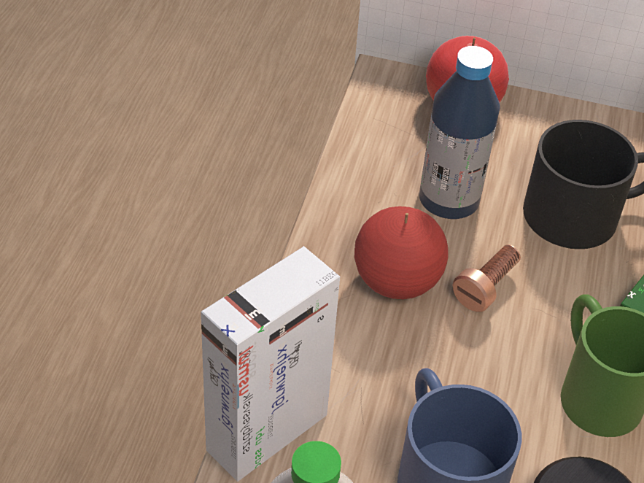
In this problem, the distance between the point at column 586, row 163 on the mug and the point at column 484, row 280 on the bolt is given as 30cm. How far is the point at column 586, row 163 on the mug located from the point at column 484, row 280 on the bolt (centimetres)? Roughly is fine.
30cm.
